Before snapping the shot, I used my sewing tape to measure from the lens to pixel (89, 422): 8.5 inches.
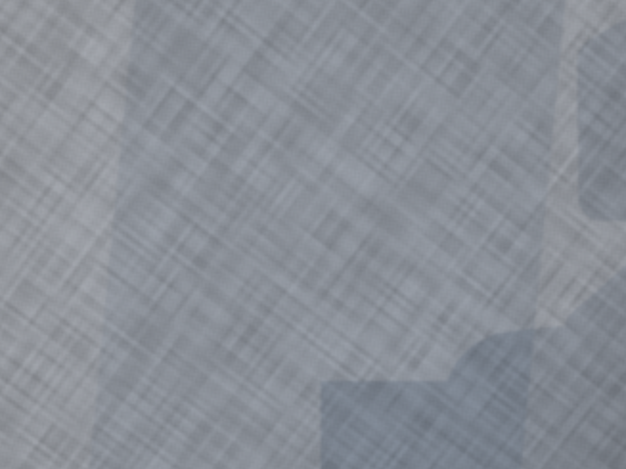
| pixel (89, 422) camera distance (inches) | 8.5 |
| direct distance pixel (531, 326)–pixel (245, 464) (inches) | 2.7 |
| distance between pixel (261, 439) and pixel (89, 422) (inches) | 1.5 |
